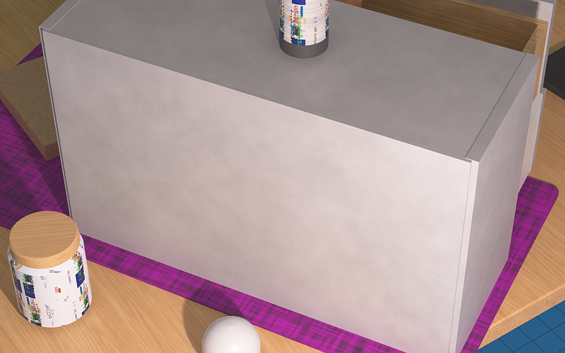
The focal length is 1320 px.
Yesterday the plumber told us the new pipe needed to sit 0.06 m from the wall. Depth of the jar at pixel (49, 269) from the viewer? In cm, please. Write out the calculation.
True size ≈ 11.7 cm
Edges: (39, 212), (58, 326)
Size in the image = √((58 - 39)² + (326 - 212)²) = 116 px
Depth = focal length · true size / size in the image = 1320 · 11.7 / 116 = 133.1 cm
